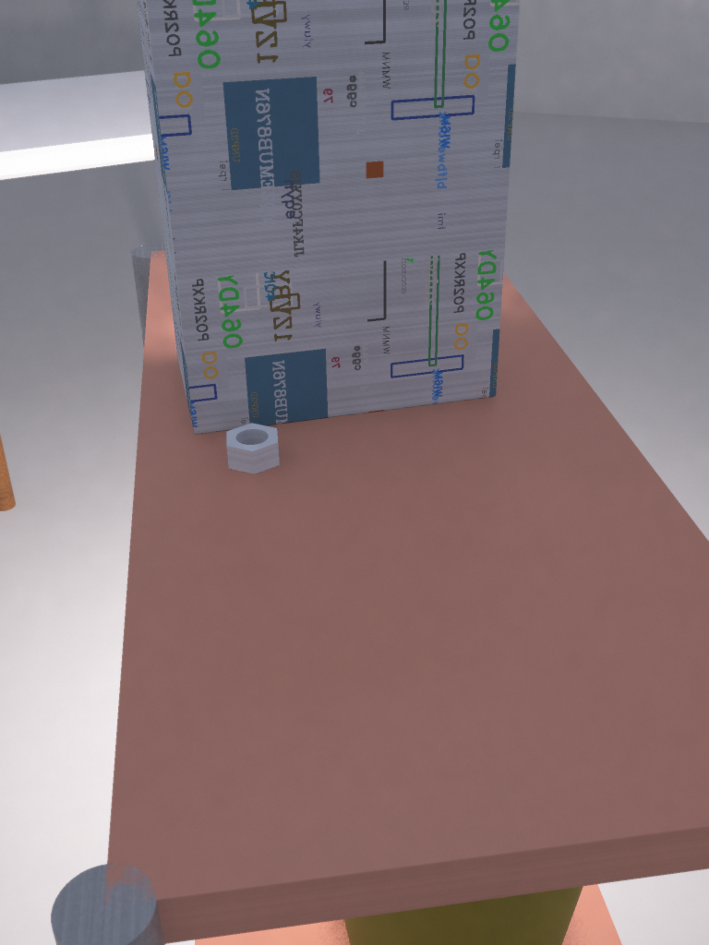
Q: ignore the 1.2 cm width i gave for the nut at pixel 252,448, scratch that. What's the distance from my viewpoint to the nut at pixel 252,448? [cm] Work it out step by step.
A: True size ≈ 1.6 cm
Edge pixels: (227, 450), (278, 446)
Size in pixels = √((278 − 227)² + (450 − 446)²) = 51 px
Focal length ≈ 1040 px
Depth = focal length × true size ÷ size in pixels = 1040 × 1.6 ÷ 51 = 32.6 cm
